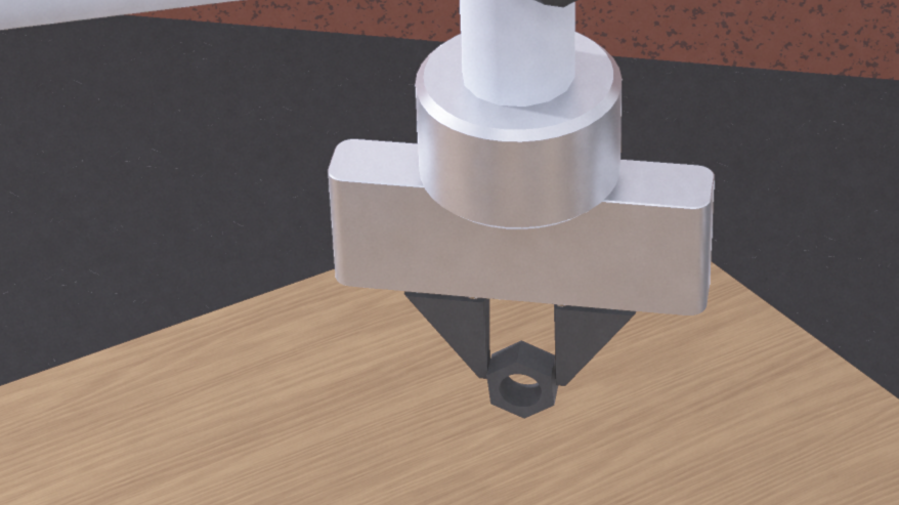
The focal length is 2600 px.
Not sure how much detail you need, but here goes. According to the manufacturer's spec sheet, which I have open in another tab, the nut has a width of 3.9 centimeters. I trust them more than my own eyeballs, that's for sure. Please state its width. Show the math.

Actual span = 3.9 cm (given)
No estimate is needed, so the answer is 3.9 cm.
